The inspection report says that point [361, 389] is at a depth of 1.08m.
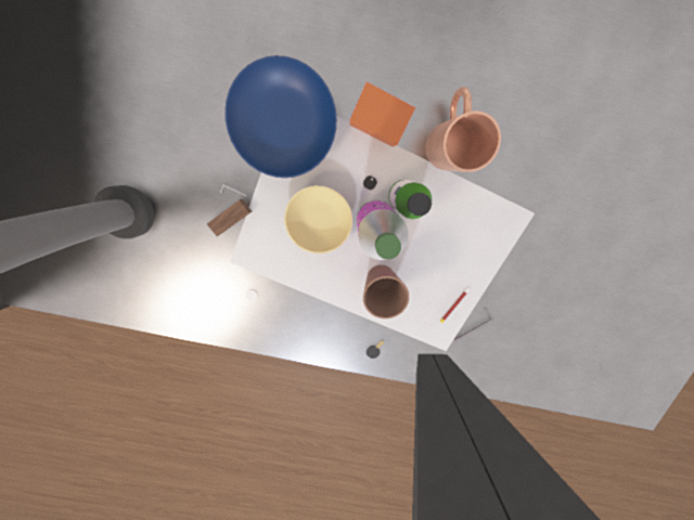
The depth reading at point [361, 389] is 1.08m.
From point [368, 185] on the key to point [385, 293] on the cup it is 0.15m.
